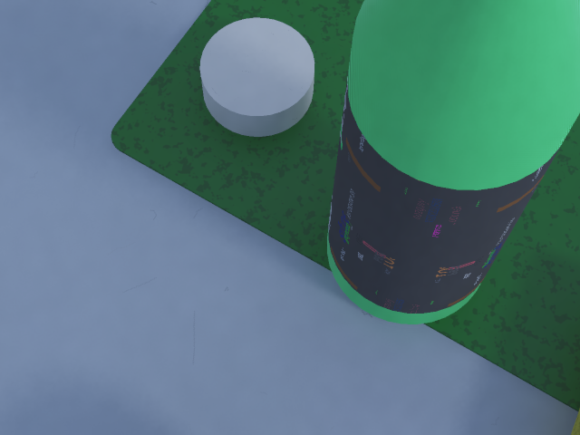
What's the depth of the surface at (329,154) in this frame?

17.2 in

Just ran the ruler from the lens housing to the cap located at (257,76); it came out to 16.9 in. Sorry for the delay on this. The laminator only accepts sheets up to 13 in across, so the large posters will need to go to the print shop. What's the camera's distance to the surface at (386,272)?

14.1 in

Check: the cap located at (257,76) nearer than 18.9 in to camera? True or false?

true

